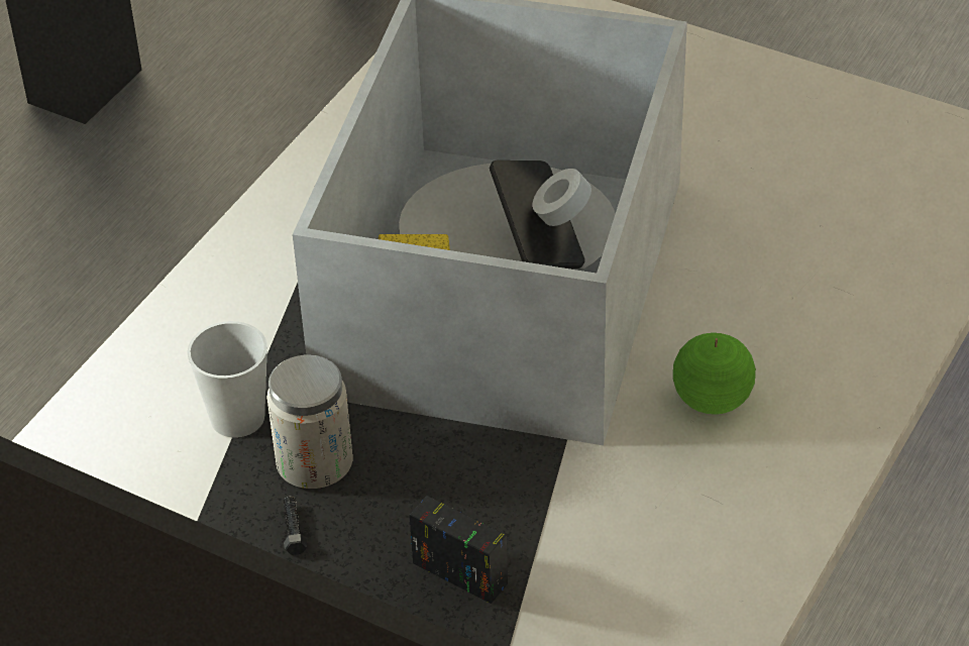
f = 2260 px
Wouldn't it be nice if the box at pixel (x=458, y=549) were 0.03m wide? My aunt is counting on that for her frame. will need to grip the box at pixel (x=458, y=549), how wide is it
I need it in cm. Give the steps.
Depth ≈ 206.6 cm
Edges: (410, 525), (506, 573)
Apparent size = sqrt((506 - 410)^2 + (573 - 525)^2) = 107 px
Real size = depth * apparent size / focal length = 206.6 * 107 / 2260 = 9.8 cm
